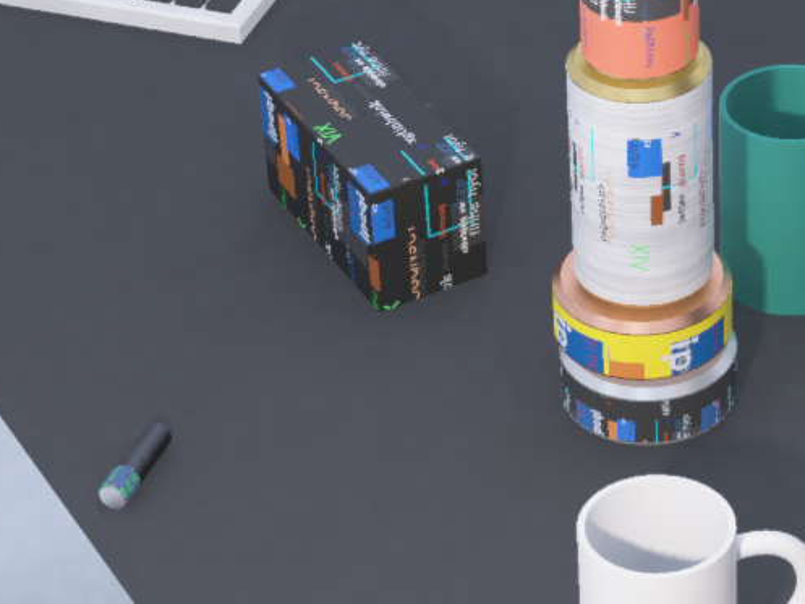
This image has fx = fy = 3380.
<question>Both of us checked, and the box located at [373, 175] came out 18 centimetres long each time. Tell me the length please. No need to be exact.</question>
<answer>18 centimetres.</answer>
